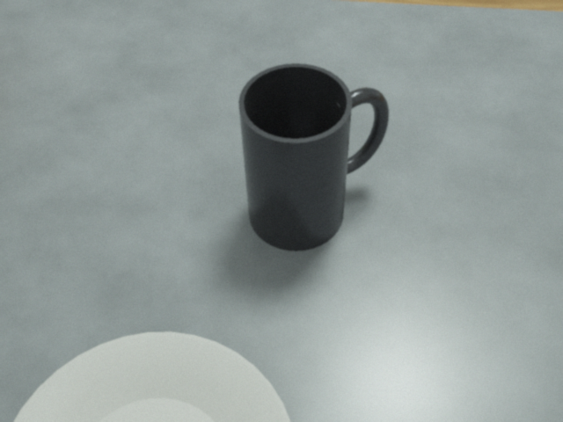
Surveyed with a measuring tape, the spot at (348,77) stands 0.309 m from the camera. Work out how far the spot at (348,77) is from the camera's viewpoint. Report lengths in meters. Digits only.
0.309
